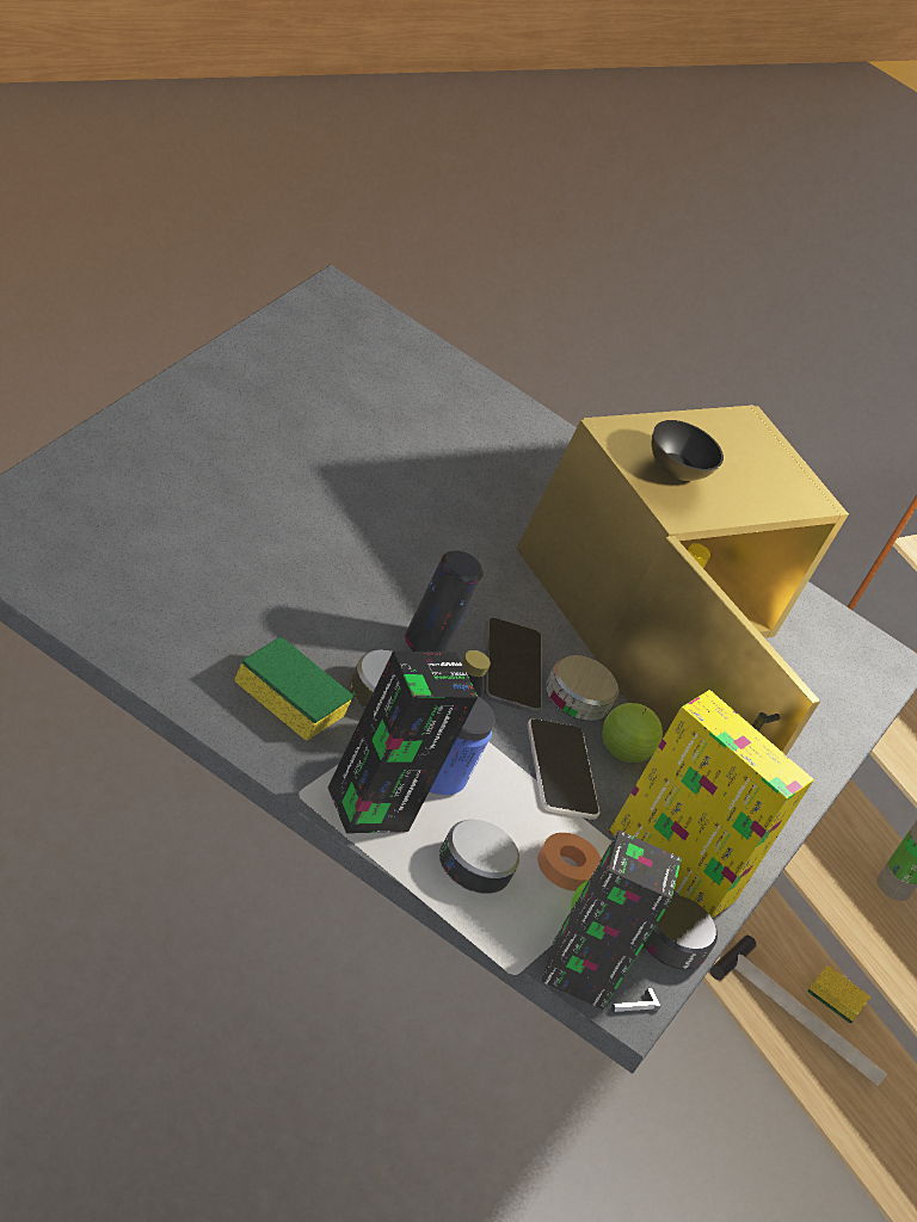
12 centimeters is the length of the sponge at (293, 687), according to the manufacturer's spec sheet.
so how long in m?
0.12m
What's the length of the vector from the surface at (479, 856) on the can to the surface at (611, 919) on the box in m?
0.2m
